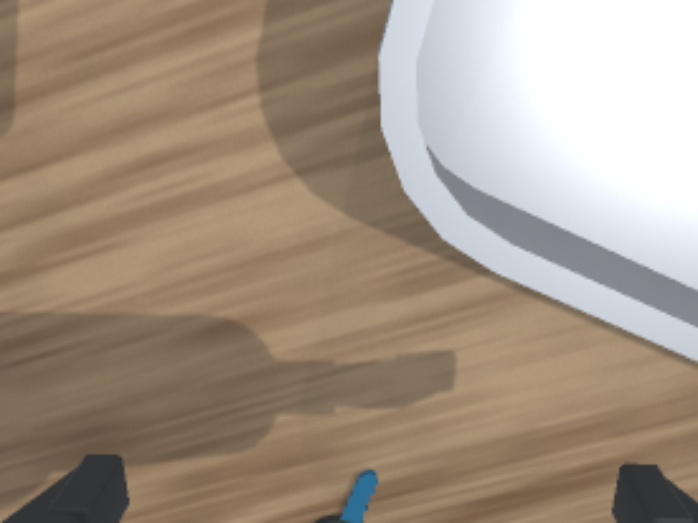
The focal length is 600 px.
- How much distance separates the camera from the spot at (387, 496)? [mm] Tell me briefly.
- The camera is separated from the spot at (387, 496) by 190mm.
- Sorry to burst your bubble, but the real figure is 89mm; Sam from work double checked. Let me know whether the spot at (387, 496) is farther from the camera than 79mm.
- yes
